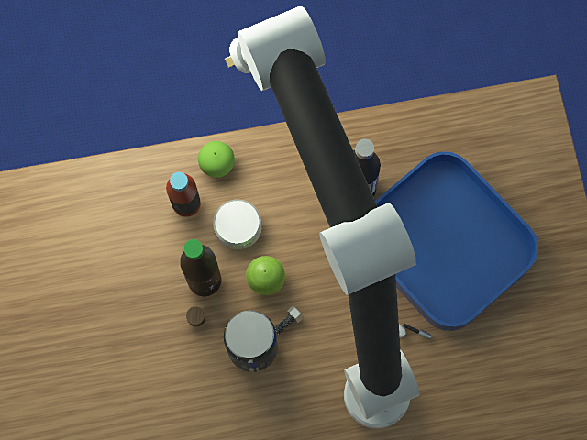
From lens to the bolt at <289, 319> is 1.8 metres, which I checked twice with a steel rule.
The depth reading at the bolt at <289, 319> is 1.8 metres.
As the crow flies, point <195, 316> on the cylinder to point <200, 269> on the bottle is 0.12 metres.
